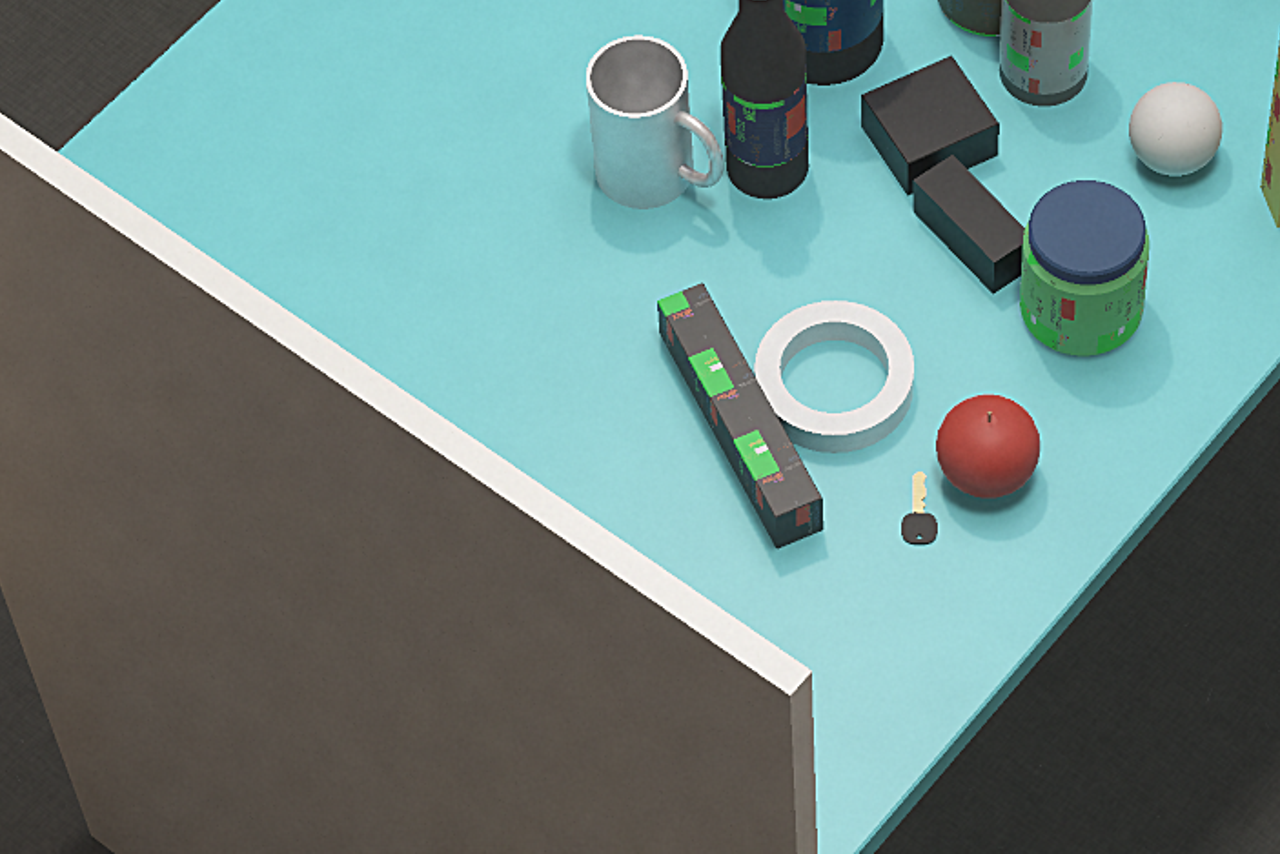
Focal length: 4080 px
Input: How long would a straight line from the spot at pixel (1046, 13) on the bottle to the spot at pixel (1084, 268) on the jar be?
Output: About 0.21 meters.
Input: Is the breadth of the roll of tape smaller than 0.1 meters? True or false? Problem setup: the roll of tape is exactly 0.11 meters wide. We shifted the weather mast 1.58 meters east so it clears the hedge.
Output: False.
